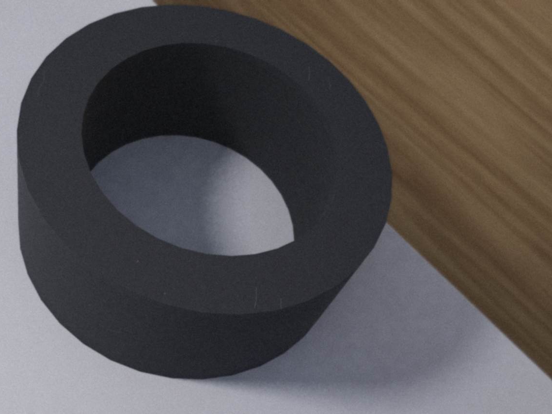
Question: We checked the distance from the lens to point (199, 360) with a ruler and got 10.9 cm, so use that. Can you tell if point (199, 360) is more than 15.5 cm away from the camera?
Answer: nope

